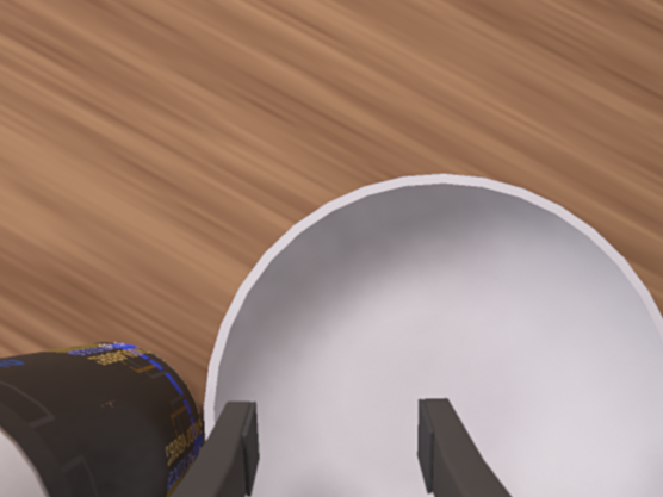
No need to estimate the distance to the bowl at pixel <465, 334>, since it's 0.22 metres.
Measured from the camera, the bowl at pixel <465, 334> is 0.22 metres away.
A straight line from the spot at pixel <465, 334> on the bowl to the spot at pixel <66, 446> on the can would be 0.16 metres long.
